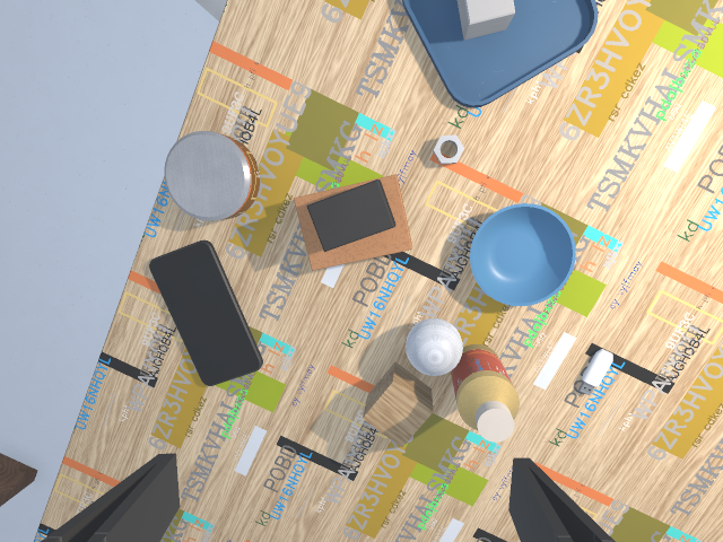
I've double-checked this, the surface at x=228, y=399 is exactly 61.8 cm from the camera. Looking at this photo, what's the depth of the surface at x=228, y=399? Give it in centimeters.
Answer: 61.8
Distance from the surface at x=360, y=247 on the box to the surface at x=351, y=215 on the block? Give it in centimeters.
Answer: 6
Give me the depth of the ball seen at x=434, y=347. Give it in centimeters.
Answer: 49.4
